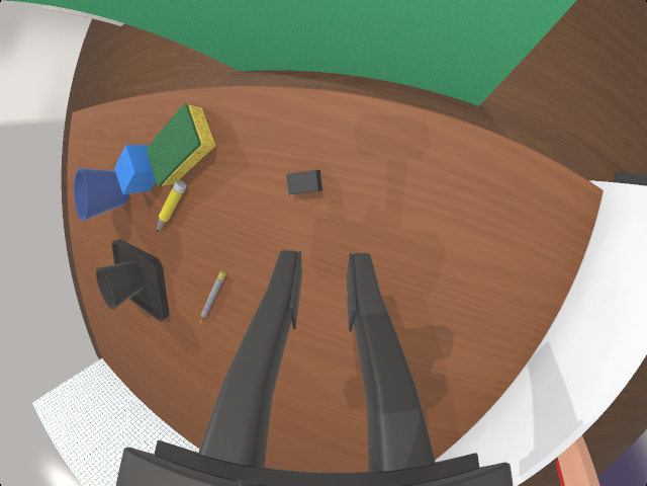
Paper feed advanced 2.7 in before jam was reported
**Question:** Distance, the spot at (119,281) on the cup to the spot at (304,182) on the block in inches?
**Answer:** The distance is about 14.2 in.

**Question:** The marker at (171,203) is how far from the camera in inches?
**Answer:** Roughly 11.5 in from the viewpoint.

